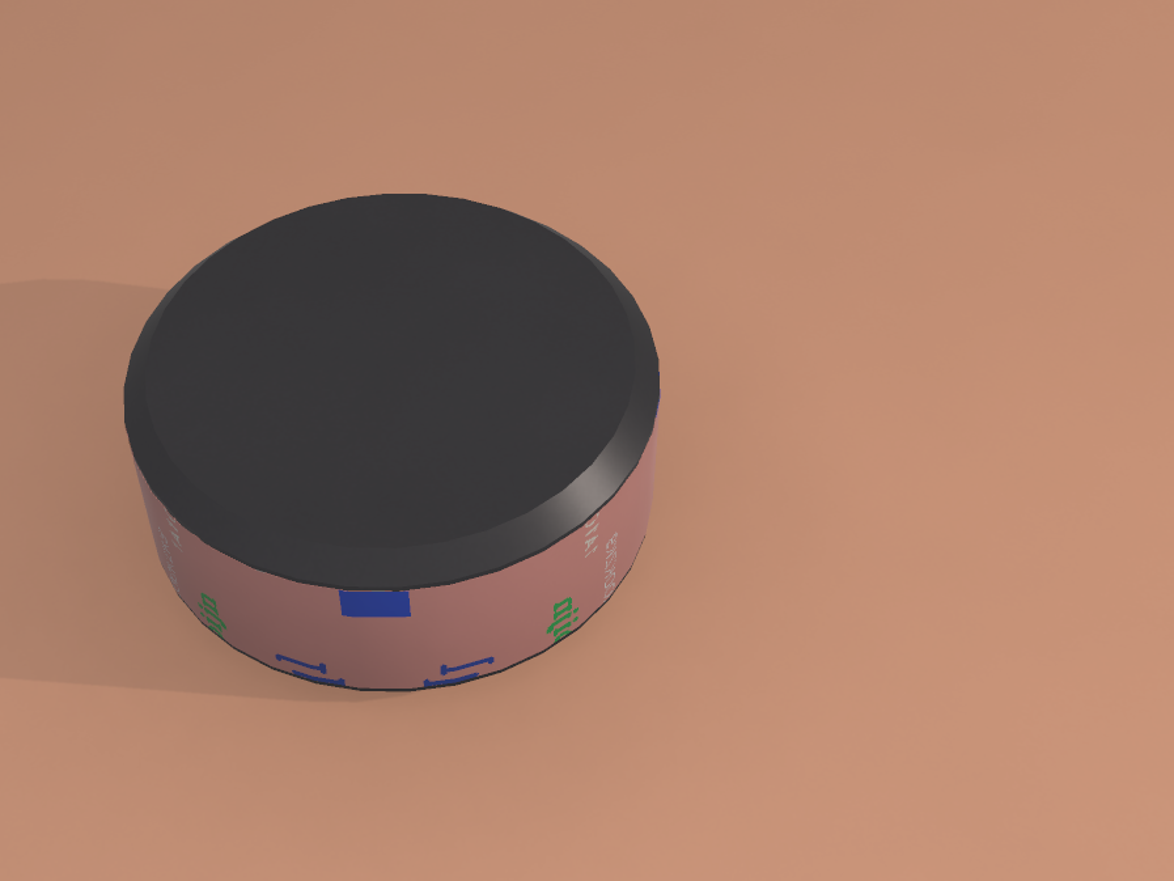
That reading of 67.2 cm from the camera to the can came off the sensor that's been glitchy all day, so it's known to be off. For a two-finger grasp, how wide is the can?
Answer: 8.1 cm
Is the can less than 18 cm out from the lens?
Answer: no
